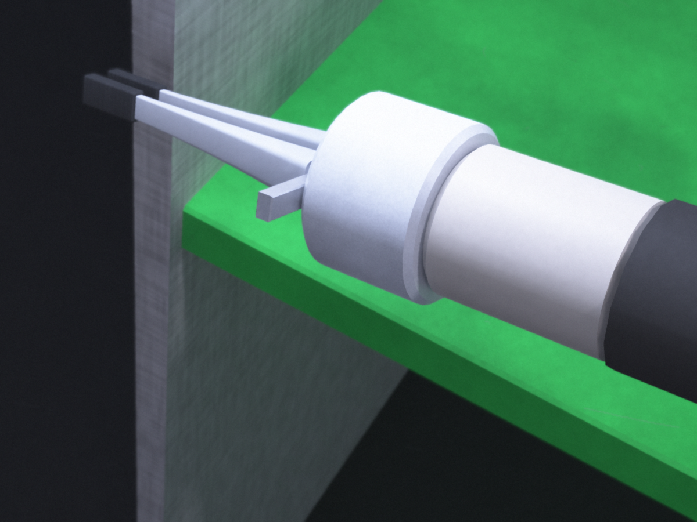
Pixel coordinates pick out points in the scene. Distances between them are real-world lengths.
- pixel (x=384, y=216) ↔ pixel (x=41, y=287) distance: 102.4 centimeters
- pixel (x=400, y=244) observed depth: 38.4 centimeters
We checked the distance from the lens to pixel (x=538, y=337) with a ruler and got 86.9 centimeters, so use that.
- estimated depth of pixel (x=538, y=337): 86.9 centimeters
